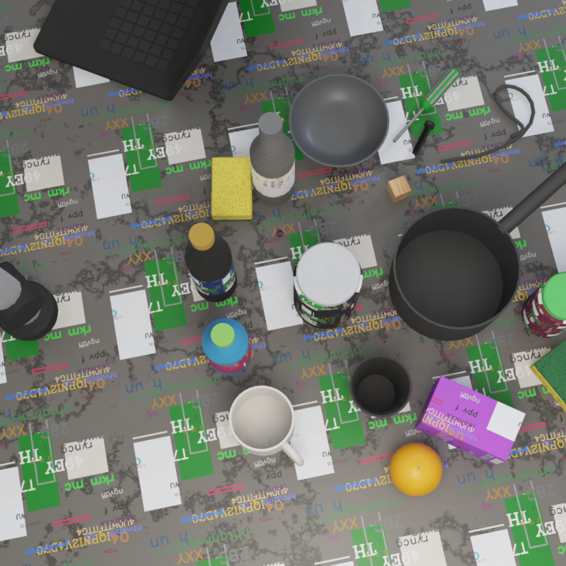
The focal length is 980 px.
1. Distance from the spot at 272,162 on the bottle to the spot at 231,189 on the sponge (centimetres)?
14
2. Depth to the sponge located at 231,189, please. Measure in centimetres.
140
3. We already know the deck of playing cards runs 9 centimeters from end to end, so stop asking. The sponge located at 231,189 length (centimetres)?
9
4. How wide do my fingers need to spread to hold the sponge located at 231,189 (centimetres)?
6
